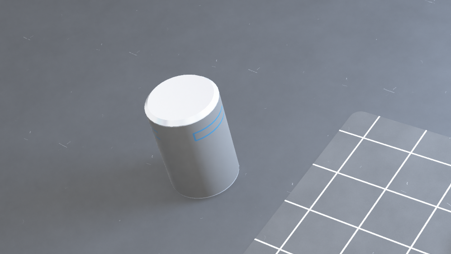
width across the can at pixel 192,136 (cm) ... 7.2
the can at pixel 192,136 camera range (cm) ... 77.8
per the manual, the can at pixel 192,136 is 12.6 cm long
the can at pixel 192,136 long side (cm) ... 12.6
